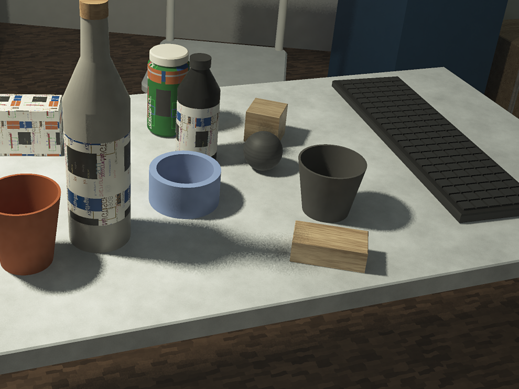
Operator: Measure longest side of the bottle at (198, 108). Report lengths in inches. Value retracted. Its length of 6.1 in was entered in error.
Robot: 5.5 in
